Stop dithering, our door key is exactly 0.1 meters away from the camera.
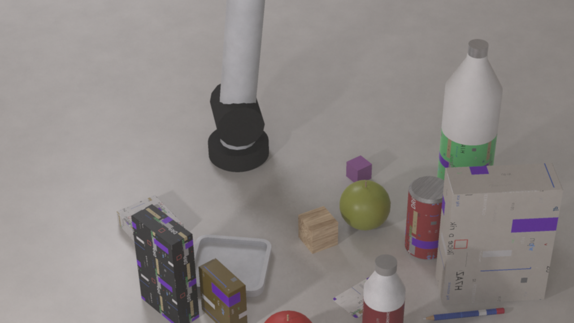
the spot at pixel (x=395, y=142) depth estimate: 2.01 meters
